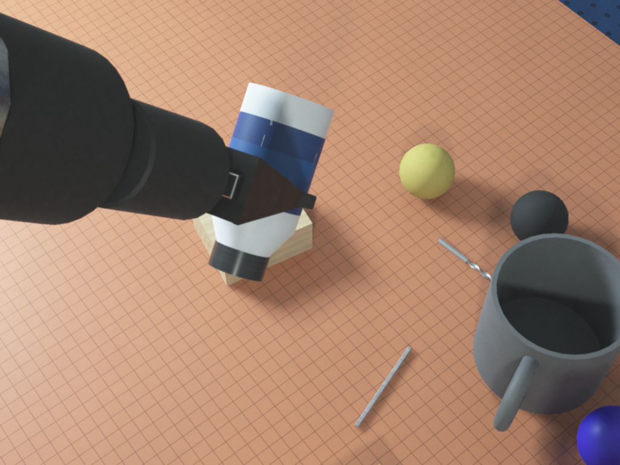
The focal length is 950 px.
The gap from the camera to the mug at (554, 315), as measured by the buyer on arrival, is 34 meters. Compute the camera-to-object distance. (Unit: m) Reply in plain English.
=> 34 meters can't be right. It looks like about 0.633 meters.
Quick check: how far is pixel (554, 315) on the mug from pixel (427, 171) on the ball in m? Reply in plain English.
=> Estimated: 0.131 meters.
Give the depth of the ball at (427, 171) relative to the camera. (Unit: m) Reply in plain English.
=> About 0.662 meters from the camera.
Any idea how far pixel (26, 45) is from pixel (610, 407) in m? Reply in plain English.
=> Just about 0.416 meters.
